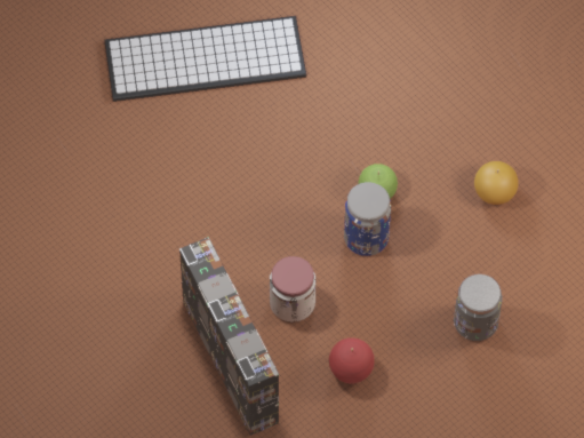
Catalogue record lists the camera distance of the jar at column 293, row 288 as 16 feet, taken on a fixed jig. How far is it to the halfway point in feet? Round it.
8 feet

